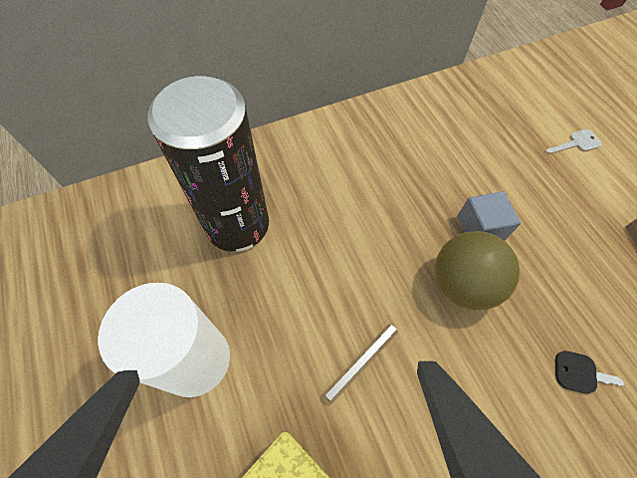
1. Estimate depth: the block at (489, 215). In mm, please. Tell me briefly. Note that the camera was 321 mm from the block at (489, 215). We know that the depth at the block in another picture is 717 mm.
321 mm.
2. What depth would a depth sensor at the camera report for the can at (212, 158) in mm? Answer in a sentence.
It's 227 mm away.
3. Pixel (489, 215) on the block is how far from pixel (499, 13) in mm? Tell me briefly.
1821 mm
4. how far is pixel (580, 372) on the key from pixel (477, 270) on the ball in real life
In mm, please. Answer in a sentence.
It comes to 117 mm.
